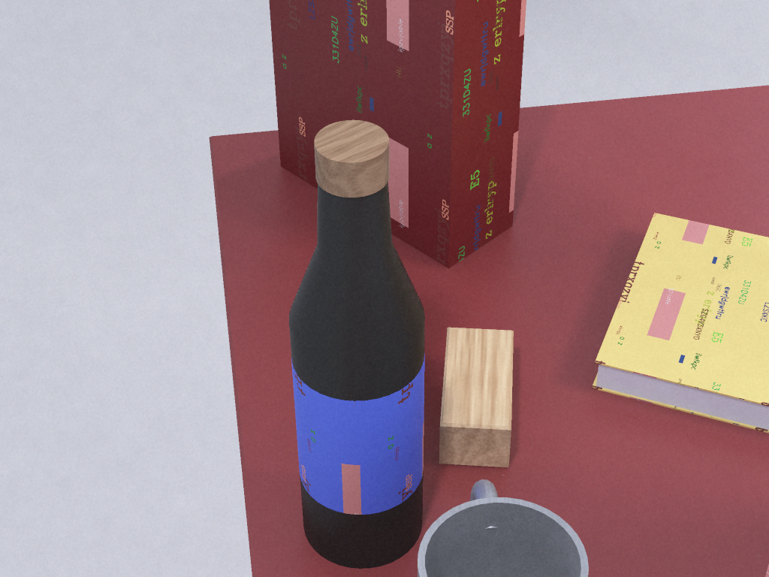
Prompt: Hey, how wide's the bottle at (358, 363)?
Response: about 58 millimeters

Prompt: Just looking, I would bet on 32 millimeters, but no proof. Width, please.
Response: about 58 millimeters

